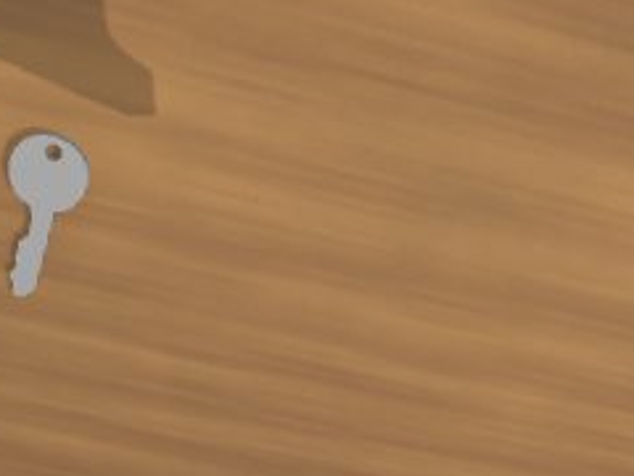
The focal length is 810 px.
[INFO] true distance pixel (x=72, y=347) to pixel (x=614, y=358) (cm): 14
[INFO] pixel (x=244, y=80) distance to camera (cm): 19
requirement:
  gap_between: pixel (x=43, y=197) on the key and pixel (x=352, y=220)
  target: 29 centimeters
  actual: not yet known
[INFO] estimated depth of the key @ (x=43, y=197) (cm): 19
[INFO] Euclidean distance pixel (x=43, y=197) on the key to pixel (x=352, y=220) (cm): 7
